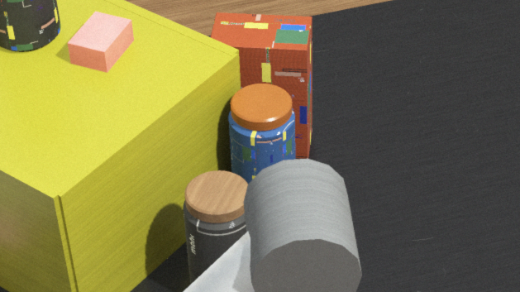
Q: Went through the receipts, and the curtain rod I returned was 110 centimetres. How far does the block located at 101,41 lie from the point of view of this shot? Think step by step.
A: True span ≈ 6.6 cm
Endpoints: (81, 65), (120, 17)
Span in the image = √((120 − 81)² + (65 − 17)²) = 62 px
Focal length ≈ 1310 px
Depth = focal length × true span ÷ span in the image = 1310 × 6.6 ÷ 62 = 139.5 cm
